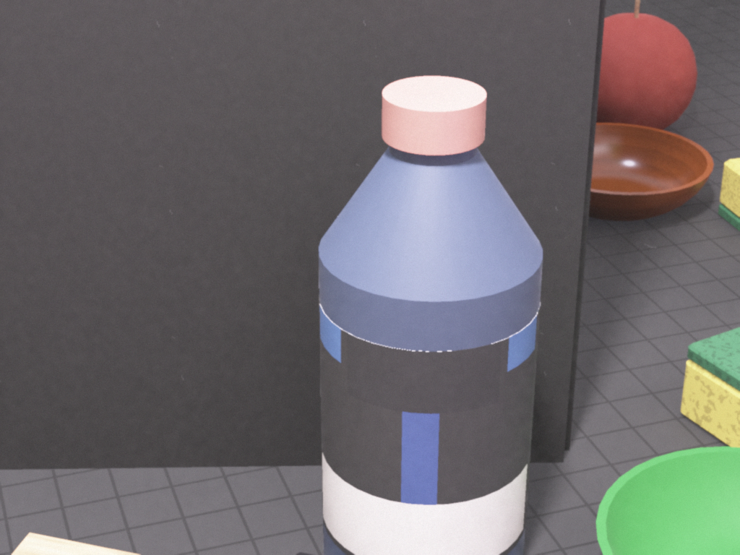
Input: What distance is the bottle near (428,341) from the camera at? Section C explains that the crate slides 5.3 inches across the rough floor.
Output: Roughly 15.8 inches.
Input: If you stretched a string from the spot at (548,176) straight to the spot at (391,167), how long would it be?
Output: Somewhere around 3.3 inches.
